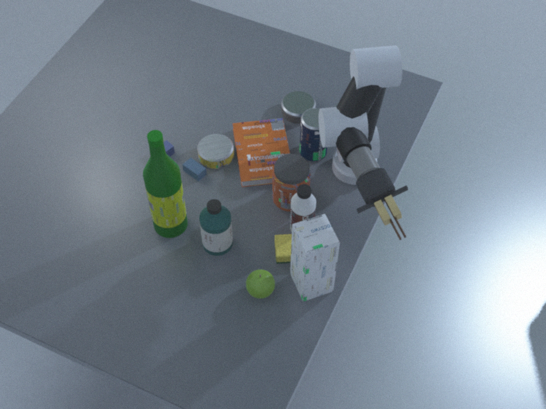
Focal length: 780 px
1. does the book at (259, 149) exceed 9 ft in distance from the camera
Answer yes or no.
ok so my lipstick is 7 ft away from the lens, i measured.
no
